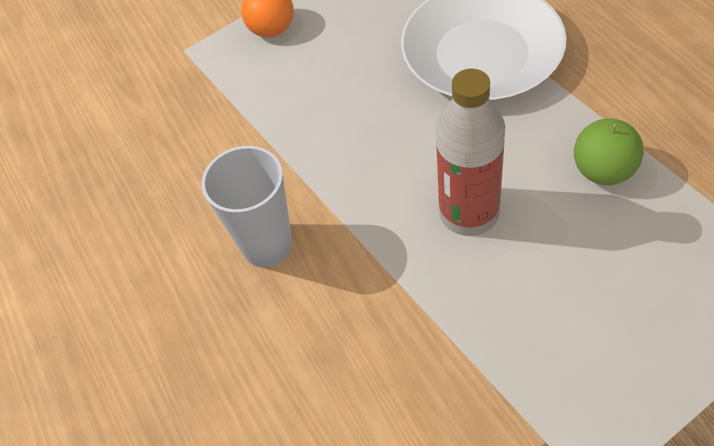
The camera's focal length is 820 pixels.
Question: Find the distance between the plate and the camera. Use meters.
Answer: 0.915 metres

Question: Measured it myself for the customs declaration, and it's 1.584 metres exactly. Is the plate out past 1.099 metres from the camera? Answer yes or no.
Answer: yes

